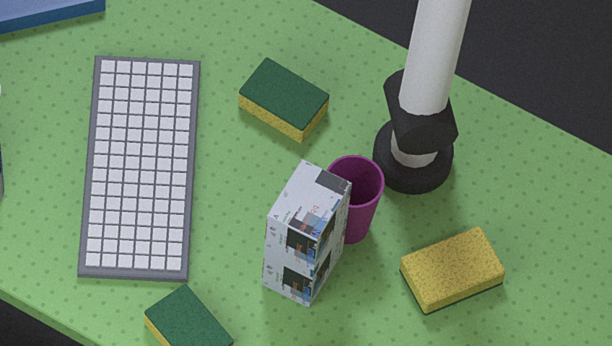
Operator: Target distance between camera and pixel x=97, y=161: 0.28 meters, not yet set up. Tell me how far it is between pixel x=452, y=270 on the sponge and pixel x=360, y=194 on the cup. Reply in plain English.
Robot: roughly 0.14 meters
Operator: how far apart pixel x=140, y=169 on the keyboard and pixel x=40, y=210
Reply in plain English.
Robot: approx 0.13 meters
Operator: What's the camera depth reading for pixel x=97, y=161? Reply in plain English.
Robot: It's 3.28 meters away.
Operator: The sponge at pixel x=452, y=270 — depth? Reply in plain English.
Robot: About 3.22 meters.
